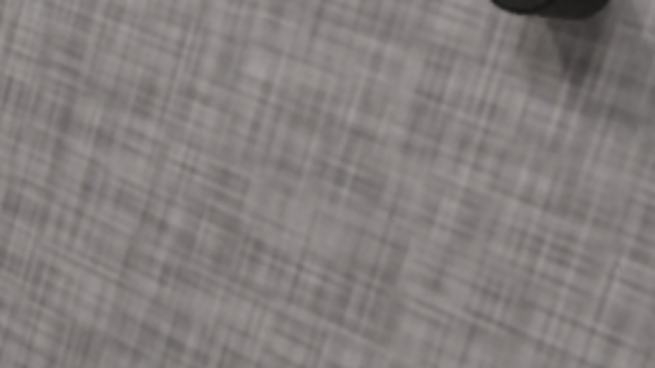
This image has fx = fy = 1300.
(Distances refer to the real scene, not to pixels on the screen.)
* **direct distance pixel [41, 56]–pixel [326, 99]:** 8.9 centimeters
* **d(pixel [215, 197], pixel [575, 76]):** 10.1 centimeters
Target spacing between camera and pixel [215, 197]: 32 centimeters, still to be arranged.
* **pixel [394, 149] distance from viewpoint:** 31.4 centimeters
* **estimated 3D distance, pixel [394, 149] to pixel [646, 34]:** 6.7 centimeters
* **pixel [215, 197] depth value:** 33.9 centimeters
